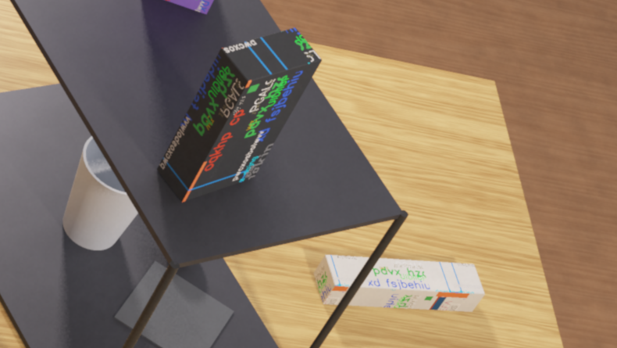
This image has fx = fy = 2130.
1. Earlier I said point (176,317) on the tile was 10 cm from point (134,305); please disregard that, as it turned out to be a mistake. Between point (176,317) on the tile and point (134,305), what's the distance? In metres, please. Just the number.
0.05
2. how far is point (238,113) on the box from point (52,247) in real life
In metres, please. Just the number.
0.43
